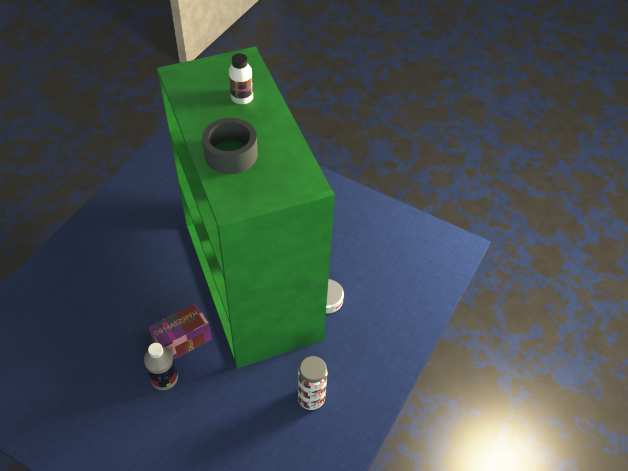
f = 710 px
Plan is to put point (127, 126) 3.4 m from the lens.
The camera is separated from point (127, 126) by 3.1 m.
